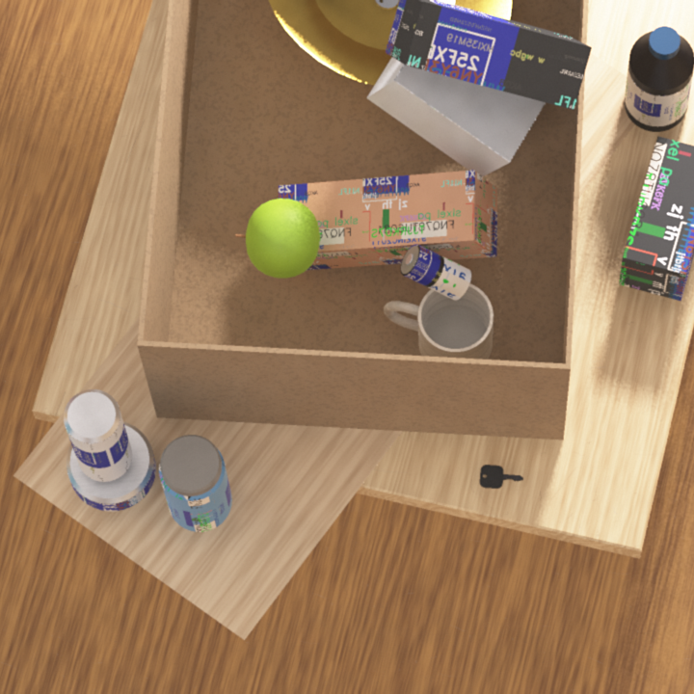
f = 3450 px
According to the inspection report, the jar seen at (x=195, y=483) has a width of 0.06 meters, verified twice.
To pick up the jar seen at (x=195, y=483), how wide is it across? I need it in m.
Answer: 0.06 meters
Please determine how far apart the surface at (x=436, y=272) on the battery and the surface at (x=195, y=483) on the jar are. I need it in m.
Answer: roughly 0.31 meters
